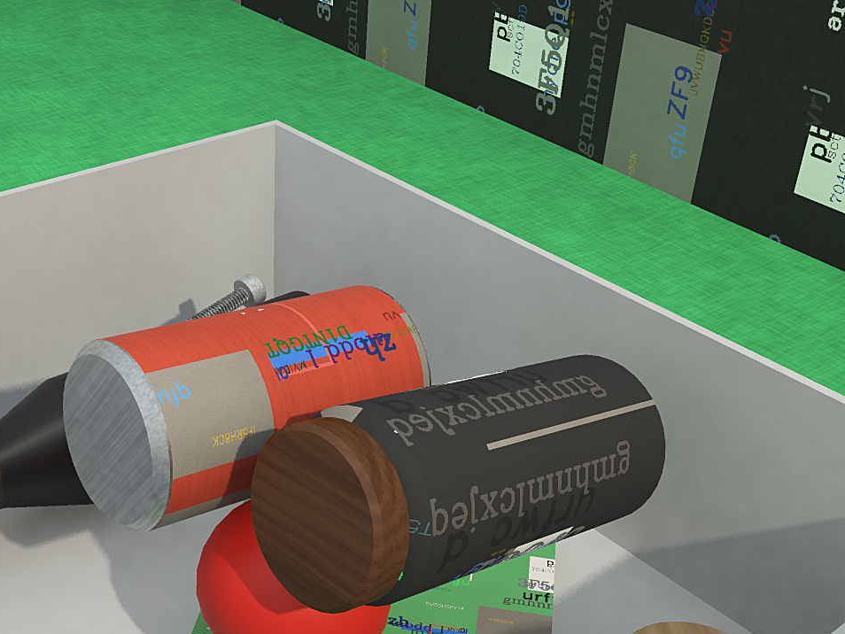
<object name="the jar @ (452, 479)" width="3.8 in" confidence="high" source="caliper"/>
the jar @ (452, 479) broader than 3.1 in yes
